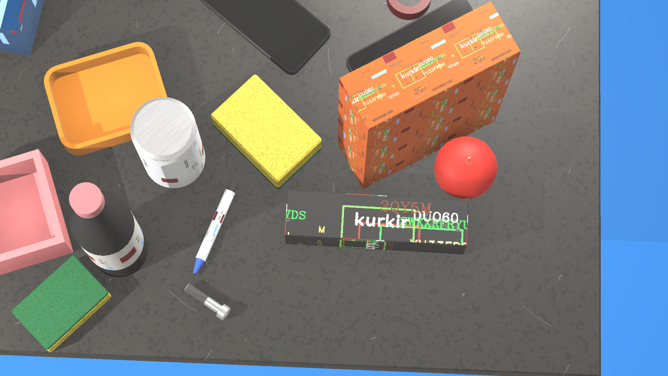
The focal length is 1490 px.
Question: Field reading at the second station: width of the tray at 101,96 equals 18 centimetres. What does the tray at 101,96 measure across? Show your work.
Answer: Actual size = 18.0 cm (from the question)
No estimate is needed, so the answer is 18.0 cm.
